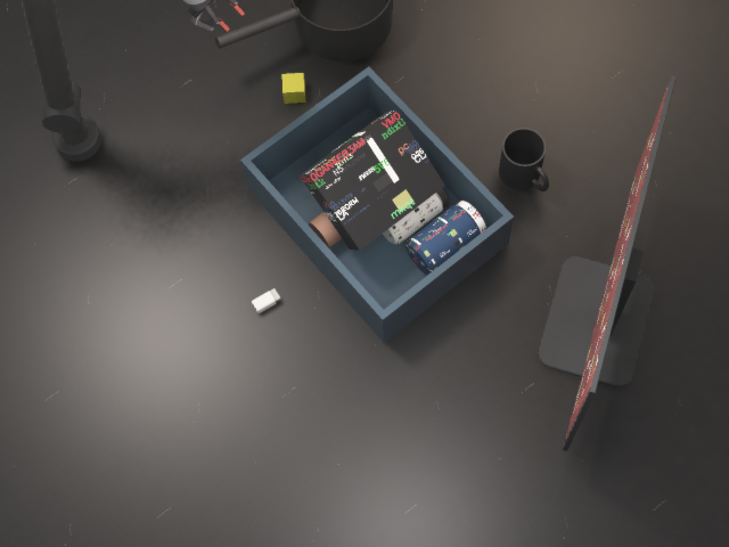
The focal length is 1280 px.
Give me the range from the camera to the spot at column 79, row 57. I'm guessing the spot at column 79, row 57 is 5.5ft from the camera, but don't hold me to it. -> 8.3ft
